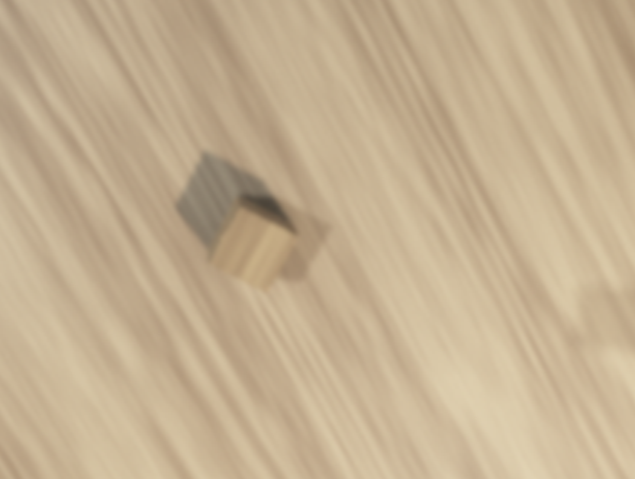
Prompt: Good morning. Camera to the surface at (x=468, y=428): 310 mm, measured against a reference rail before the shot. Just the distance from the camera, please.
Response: The distance from the camera to the surface at (x=468, y=428) is 310 mm.

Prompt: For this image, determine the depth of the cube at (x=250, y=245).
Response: Relative to the camera, the cube at (x=250, y=245) sits at a depth of 274 mm.

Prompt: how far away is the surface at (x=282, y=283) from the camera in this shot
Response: The surface at (x=282, y=283) is at a depth of 295 mm.

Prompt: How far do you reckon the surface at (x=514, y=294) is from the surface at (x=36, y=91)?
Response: Taking depth into account, the surface at (x=514, y=294) and the surface at (x=36, y=91) are 147 mm apart.

